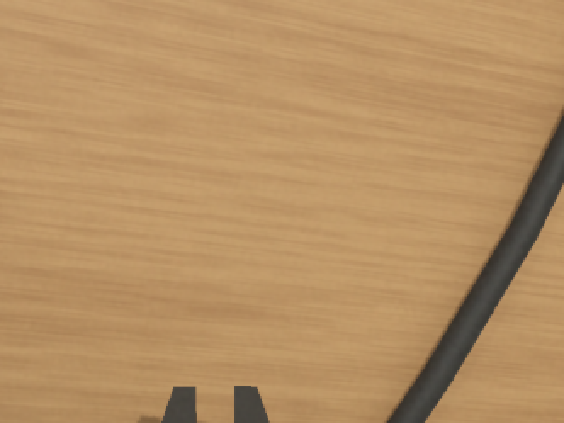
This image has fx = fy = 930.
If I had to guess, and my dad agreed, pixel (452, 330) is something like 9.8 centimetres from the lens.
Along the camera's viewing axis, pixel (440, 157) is 20.4 centimetres out.
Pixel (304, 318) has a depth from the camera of 19.9 centimetres.
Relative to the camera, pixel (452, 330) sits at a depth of 20.8 centimetres.
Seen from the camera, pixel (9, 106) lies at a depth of 16.8 centimetres.
